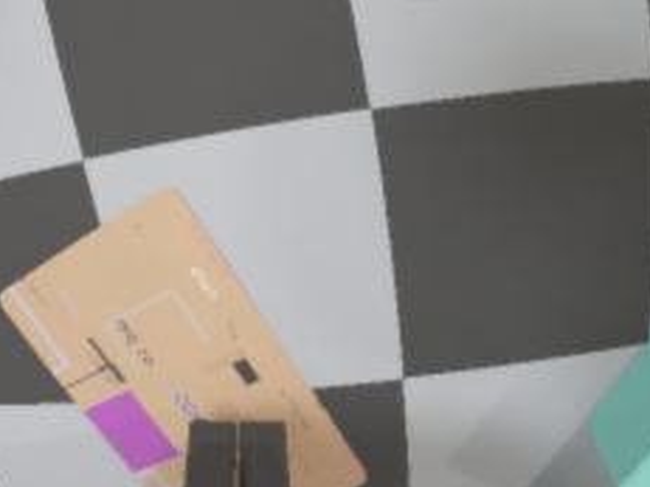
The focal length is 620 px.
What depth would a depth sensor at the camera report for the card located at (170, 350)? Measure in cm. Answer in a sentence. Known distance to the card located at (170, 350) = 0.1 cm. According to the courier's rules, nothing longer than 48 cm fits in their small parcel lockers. Roughly 13.4 cm. The 0.1 cm figure must have the wrong number or unit.
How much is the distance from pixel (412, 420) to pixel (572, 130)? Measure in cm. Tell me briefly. Roughly 7.3 cm in a straight line.
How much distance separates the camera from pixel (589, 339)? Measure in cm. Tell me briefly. Depth: 13.1 cm.
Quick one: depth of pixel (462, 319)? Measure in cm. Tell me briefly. 13 cm.
